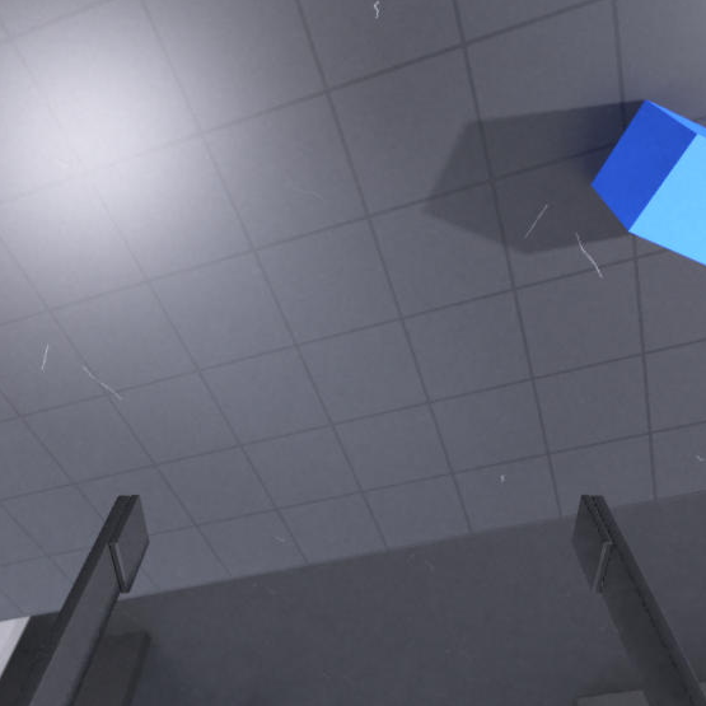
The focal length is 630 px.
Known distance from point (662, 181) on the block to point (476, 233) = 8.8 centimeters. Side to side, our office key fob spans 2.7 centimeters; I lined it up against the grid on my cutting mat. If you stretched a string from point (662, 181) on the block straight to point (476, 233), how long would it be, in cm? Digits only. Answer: 8.8
